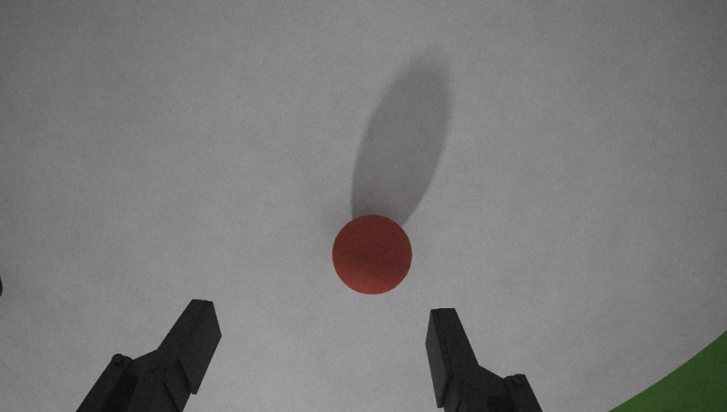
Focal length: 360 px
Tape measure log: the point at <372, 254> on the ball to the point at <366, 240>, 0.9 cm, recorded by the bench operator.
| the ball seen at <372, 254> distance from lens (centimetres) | 21.1 |
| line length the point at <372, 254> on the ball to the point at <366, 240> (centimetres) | 0.9 |
